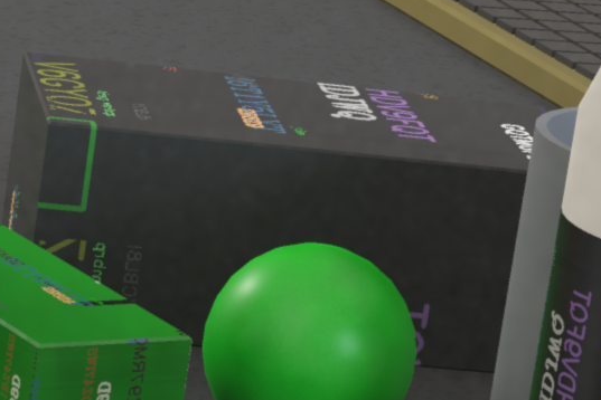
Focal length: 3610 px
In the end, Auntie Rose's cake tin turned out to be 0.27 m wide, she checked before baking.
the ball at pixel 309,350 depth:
0.931 m
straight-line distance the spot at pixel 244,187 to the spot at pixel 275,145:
0.015 m
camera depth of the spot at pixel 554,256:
0.788 m
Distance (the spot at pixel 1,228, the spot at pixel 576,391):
0.263 m
